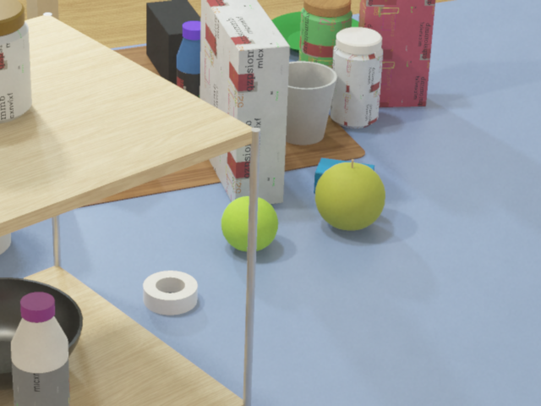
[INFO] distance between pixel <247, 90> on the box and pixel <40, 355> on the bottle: 0.51 meters
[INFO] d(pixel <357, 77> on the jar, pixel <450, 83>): 0.23 meters
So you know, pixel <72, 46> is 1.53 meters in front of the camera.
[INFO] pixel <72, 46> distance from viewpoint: 1.53 meters
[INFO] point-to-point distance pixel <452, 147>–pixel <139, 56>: 0.49 meters
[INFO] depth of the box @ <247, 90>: 1.81 meters
